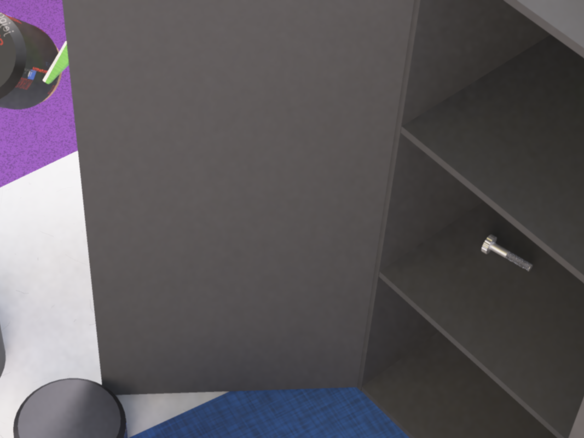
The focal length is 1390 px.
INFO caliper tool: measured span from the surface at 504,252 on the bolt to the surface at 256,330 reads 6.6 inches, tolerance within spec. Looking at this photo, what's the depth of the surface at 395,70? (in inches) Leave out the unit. 28.8
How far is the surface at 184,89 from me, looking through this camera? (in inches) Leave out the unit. 28.7
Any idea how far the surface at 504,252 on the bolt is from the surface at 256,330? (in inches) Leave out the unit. 6.6
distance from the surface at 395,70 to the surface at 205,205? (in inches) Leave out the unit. 5.7
